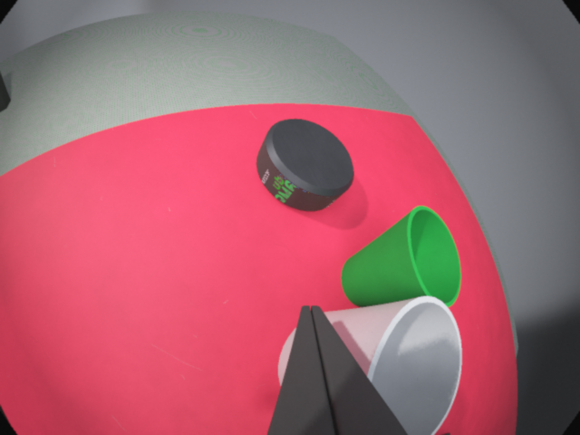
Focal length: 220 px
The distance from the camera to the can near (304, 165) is 16cm.
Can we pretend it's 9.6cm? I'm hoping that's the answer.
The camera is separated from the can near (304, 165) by 16cm.
